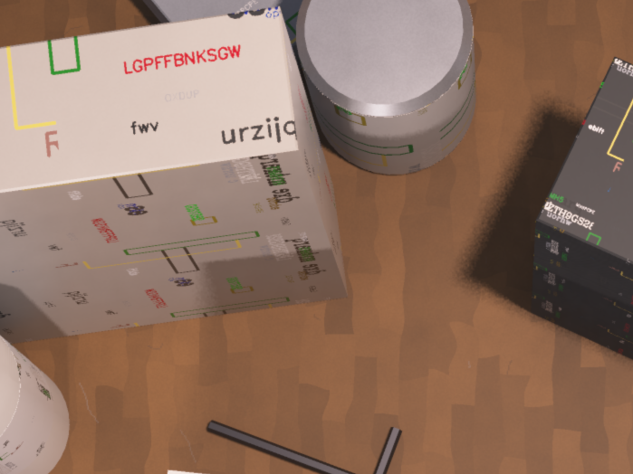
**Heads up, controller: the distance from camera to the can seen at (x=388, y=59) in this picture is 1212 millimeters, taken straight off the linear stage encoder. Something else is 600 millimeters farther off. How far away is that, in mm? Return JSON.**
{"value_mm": 1812}

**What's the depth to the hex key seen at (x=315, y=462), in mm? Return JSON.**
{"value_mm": 1300}

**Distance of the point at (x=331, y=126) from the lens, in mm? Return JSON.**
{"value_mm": 1276}

